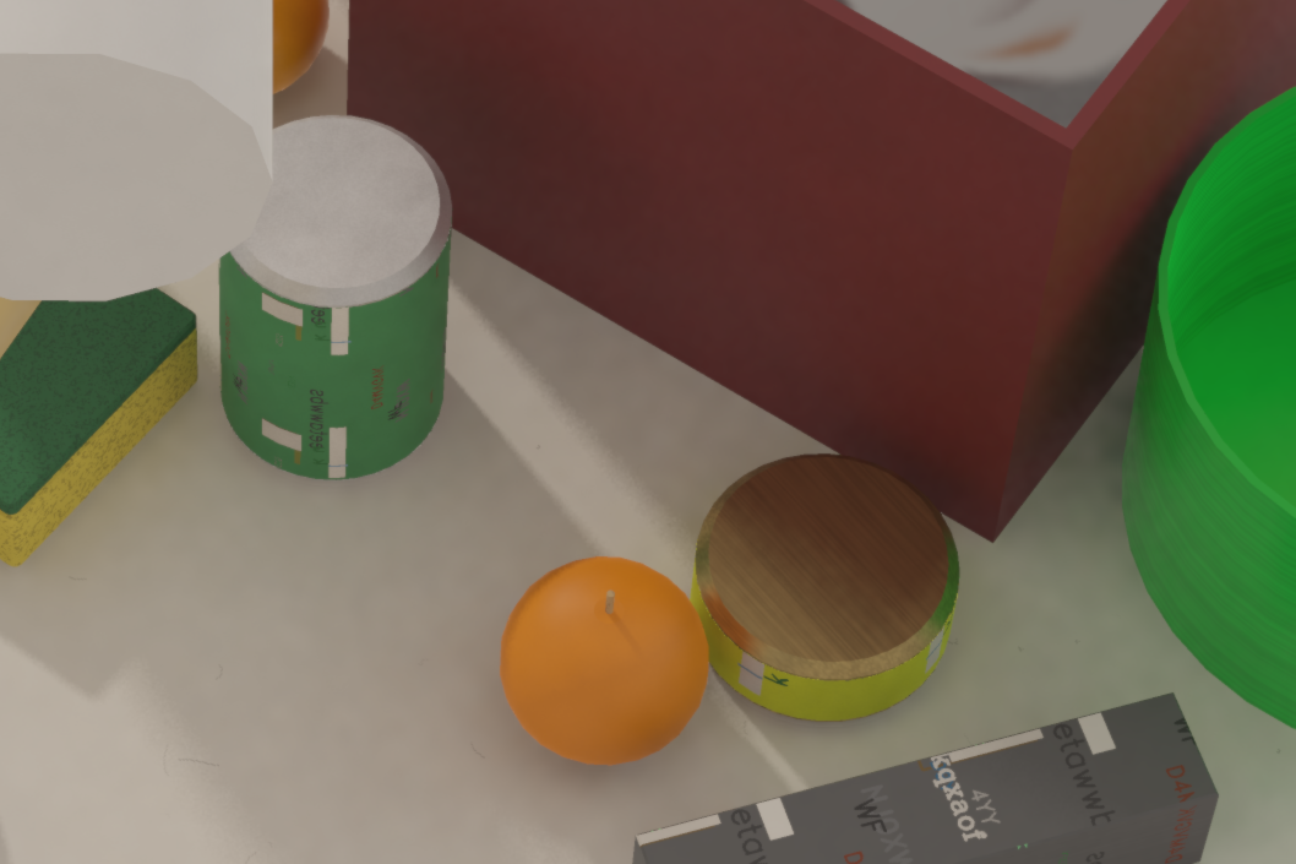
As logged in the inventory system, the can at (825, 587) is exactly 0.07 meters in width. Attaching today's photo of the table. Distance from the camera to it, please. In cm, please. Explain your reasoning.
Real size = 7.0 cm (your figure)
Edge pixels: (694, 571), (954, 604)
Size in the image = √((954 − 694)² + (604 − 571)²) = 262 px
Focal length ≈ 5670 px
Distance from the camera = focal length × real size ÷ size in the image = 5670 × 7.0 ÷ 262 = 151.5 cm
